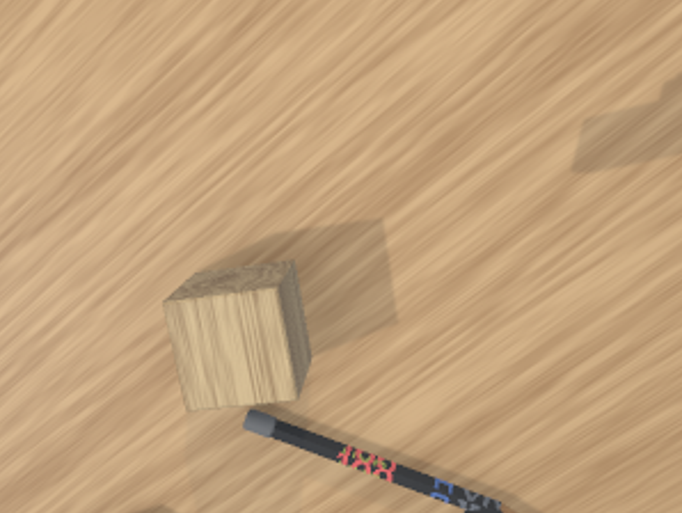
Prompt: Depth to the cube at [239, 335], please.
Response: 0.253 m

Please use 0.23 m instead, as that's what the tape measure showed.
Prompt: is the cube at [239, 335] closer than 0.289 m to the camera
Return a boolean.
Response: True

